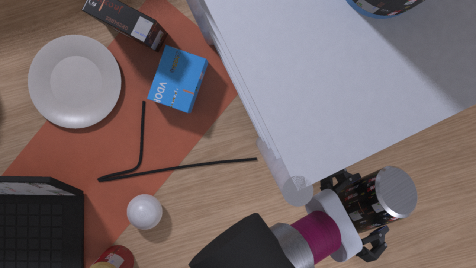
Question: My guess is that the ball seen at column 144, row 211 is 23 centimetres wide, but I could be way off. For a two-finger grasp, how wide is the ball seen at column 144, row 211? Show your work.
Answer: Distance ≈ 108.1 cm
Opposite edges: (126, 211), (162, 211)
Apparent span = 162 - 126 = 36 px
Focal length ≈ 680 px
Real span = distance · apparent span / focal length = 108.1 · 36 / 680 = 5.7 cm
